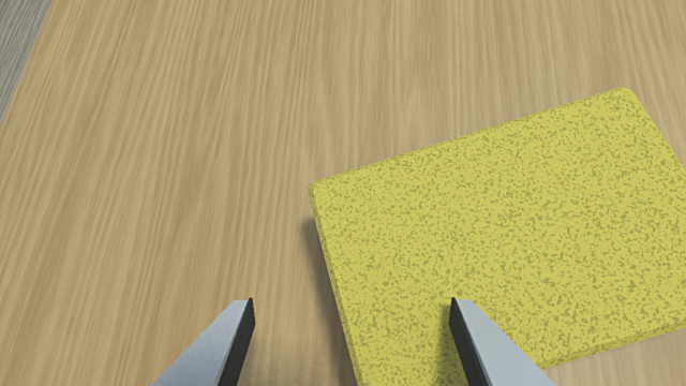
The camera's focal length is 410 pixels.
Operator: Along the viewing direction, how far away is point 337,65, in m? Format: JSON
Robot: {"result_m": 0.191}
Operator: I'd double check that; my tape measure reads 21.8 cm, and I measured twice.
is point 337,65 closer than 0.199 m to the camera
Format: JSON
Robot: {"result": false}
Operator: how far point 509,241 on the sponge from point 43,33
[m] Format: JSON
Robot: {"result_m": 0.296}
